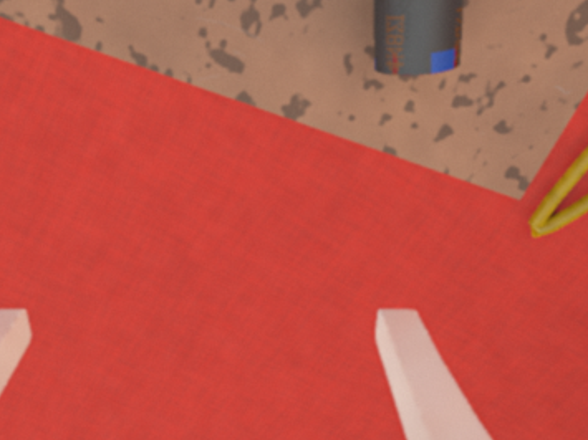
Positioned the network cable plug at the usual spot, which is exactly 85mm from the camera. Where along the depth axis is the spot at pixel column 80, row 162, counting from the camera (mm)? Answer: 251
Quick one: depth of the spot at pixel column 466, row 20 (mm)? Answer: 238
